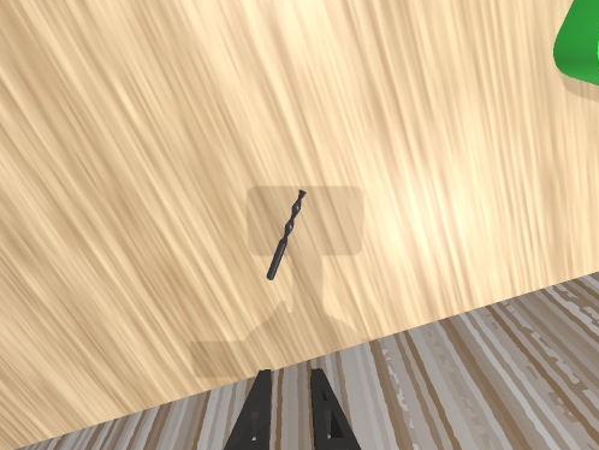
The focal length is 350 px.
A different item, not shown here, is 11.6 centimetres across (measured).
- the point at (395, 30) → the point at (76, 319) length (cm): 26.6
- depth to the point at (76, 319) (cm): 24.3
